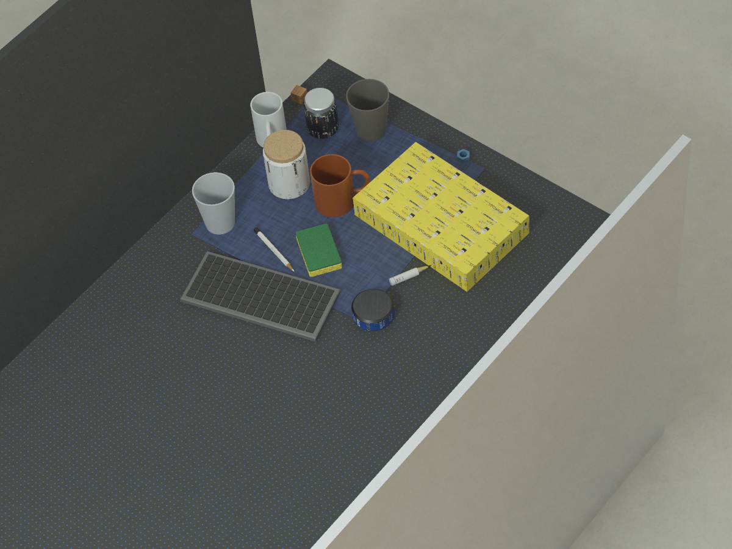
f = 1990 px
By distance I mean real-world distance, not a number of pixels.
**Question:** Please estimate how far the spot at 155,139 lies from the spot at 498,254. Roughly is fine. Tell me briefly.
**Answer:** Somewhere around 90cm.

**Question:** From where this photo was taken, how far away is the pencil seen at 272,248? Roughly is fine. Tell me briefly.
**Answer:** Estimated at 412cm.

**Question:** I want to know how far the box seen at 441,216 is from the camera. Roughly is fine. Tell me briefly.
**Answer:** It's 407cm away.

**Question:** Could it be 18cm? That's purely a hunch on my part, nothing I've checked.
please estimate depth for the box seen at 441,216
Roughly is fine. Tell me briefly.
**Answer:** That's 407cm.

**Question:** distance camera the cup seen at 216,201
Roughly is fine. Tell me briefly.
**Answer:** I'd say 417cm.

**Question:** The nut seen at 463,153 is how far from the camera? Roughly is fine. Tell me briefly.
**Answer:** I'd say 424cm.

